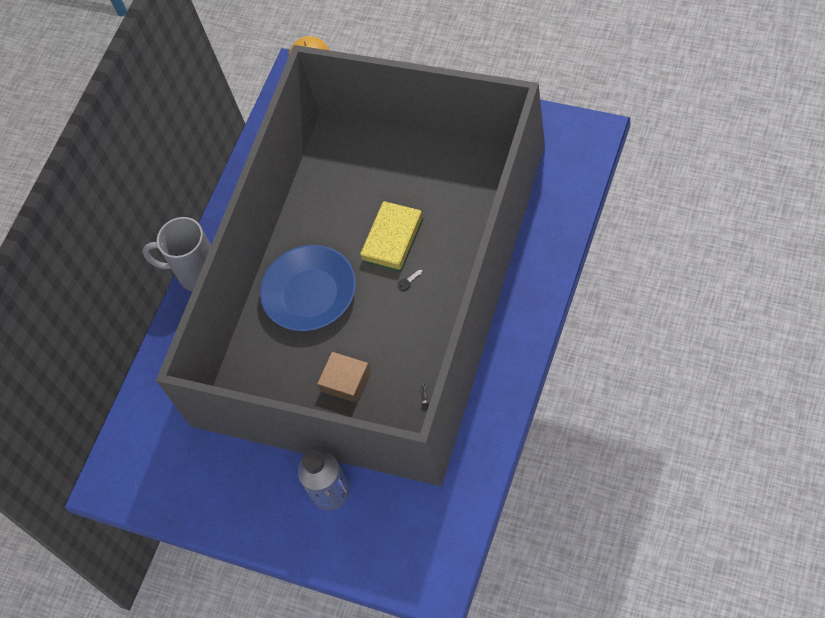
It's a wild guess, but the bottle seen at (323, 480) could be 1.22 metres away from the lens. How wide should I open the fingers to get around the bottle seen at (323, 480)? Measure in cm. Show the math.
Depth ≈ 187.8 cm
Edge pixels: (306, 489), (341, 469)
Size in pixels = √((341 - 306)² + (489 - 469)²) = 40 px
Focal length ≈ 1350 px
True size = depth · size in pixels / focal length = 187.8 · 40 / 1350 = 5.6 cm
